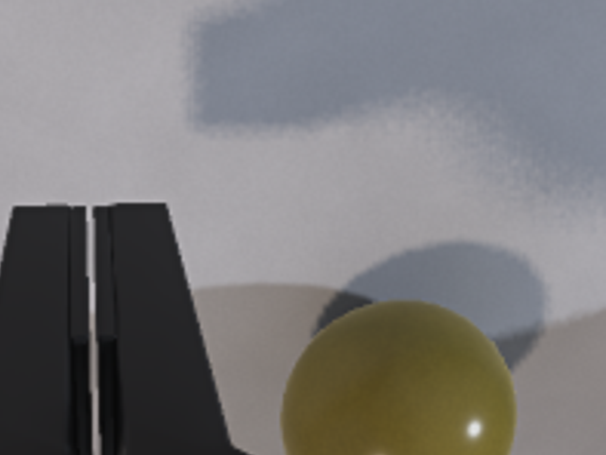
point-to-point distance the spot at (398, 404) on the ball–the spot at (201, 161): 5.2 centimeters
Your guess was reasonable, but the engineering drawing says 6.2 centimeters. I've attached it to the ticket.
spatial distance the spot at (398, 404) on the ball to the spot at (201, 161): 6.2 centimeters
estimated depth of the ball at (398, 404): 17.5 centimeters
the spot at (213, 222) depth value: 19.5 centimeters
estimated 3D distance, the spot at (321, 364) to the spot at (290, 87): 5.5 centimeters
